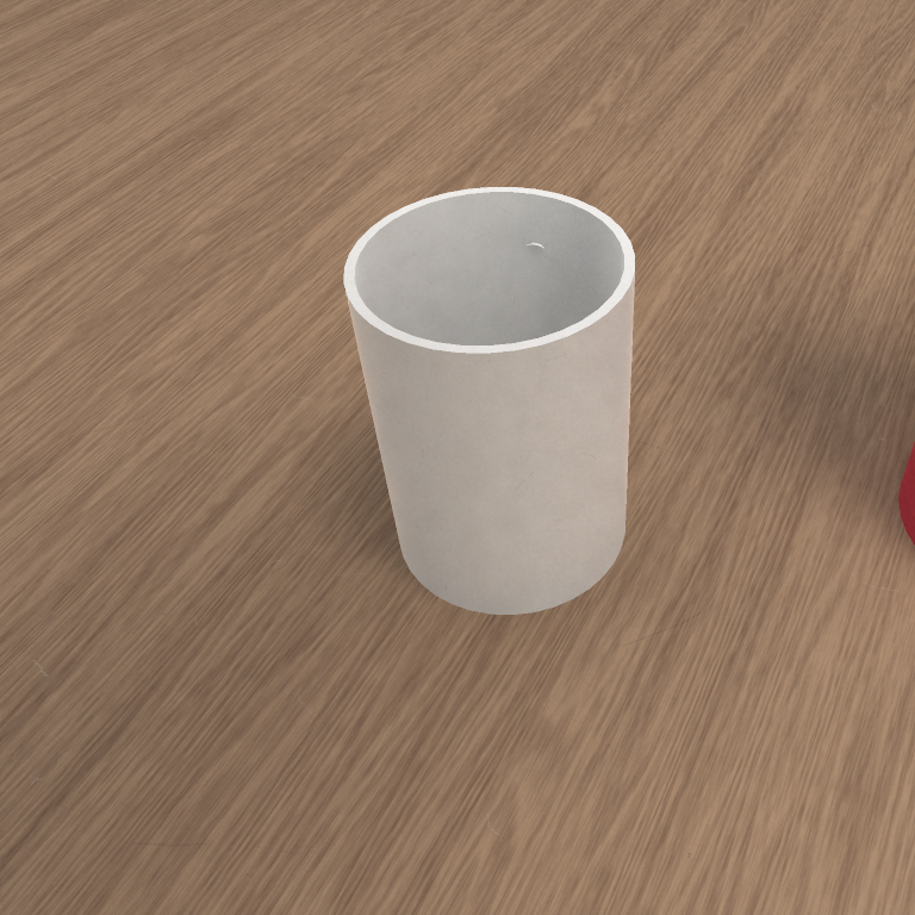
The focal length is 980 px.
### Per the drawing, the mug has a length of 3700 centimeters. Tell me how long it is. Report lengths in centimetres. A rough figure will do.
It looks closer to 14 centimeters, so I'd double-check that 3700 centimeters.

